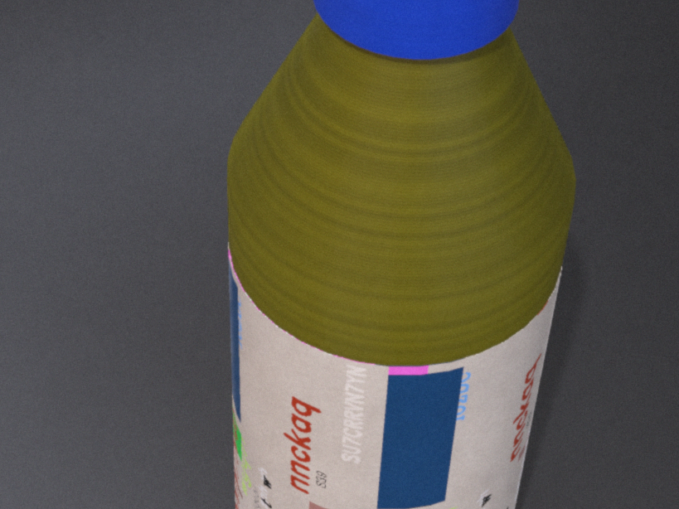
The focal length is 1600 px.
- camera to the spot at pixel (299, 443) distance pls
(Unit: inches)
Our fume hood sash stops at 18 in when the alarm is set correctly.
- 10.8 in
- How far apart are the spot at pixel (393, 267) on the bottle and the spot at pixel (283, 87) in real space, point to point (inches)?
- 1.3 in
